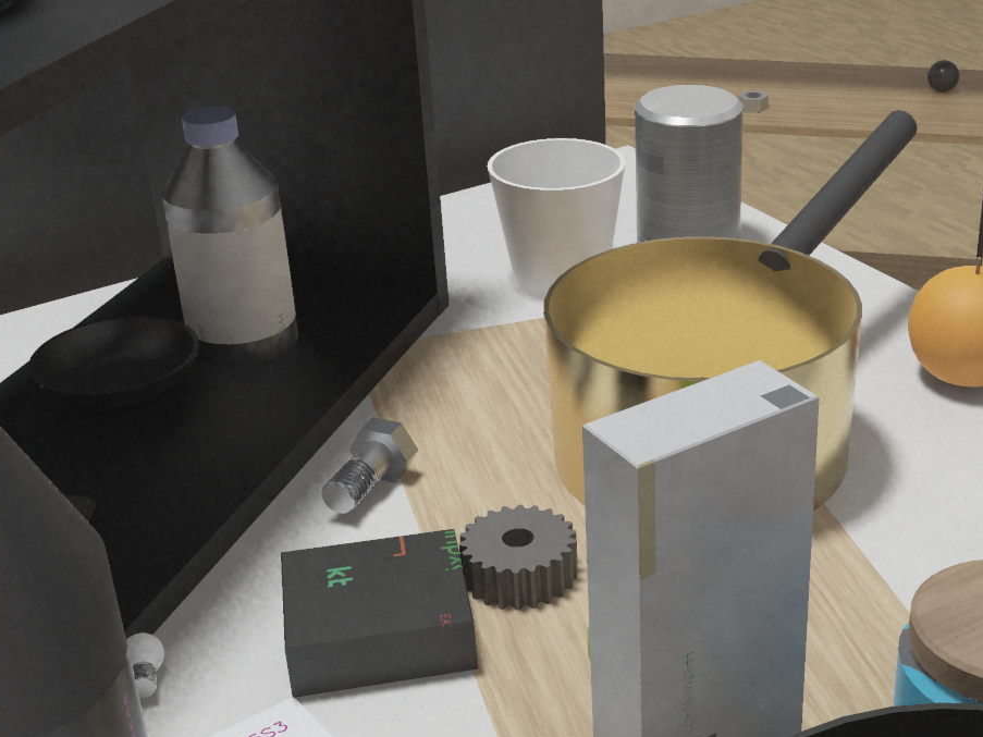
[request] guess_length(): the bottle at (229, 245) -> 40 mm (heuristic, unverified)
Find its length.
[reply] It's about 154 mm long.
